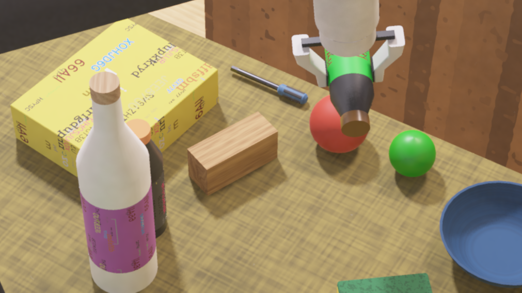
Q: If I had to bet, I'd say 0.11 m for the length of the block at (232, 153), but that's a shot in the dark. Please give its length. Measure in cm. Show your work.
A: Distance ≈ 163.4 cm
Edges: (190, 176), (275, 129)
Apparent span = sqrt((275 - 190)^2 + (176 - 129)^2) = 97 px
Focal length ≈ 1360 px
Physical span = distance * apparent span / focal length = 163.4 * 97 / 1360 = 11.7 cm
